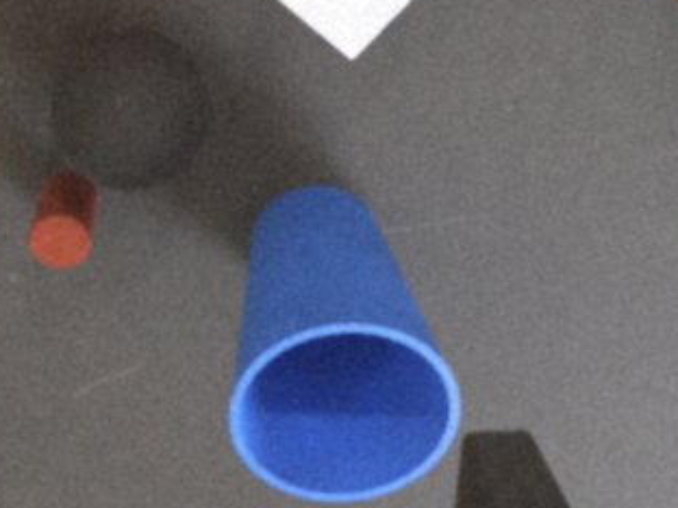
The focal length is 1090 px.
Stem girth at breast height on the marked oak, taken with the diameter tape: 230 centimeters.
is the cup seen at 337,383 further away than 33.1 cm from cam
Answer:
yep
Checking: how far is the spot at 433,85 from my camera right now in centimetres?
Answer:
40.9 cm
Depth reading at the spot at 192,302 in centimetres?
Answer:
45 cm
